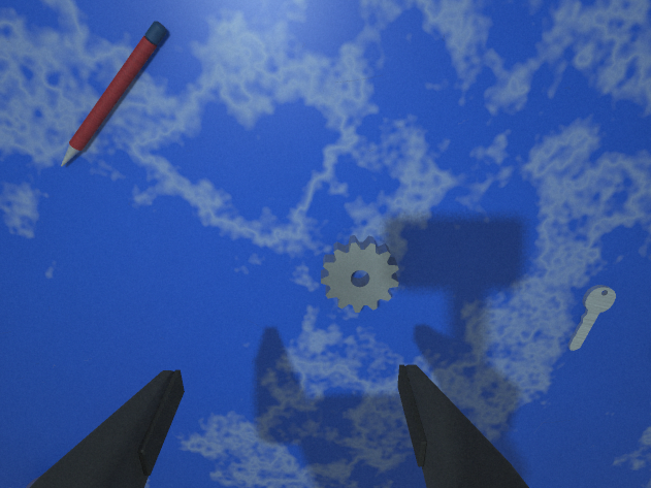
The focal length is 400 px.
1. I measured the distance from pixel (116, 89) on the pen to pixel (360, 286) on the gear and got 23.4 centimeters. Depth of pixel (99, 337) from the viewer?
The camera is 37.6 centimeters from pixel (99, 337).
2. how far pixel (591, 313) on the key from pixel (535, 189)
I get 13.5 centimeters.
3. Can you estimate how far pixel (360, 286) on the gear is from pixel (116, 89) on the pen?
I get 23.4 centimeters.
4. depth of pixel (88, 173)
The camera is 31.7 centimeters from pixel (88, 173).
